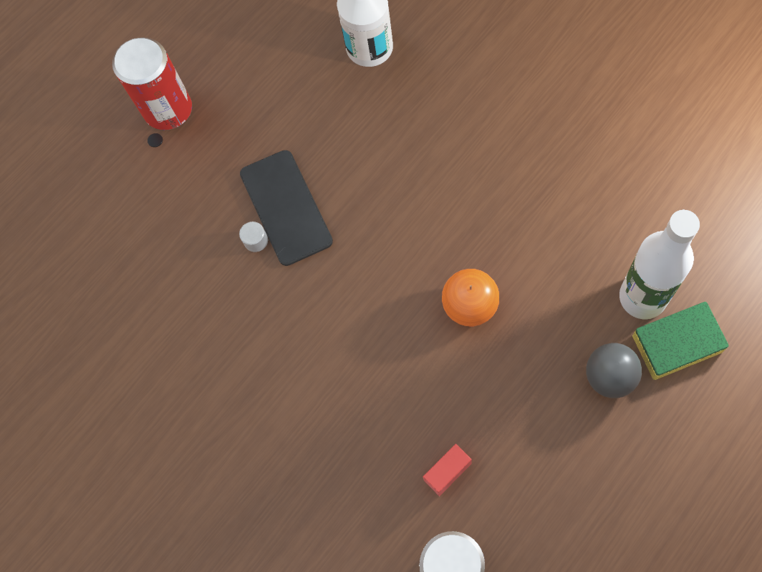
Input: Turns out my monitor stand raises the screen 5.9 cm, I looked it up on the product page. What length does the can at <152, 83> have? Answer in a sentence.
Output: It comes to about 12.8 cm.
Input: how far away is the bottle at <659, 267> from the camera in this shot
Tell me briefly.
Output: 102.1 cm, roughly.
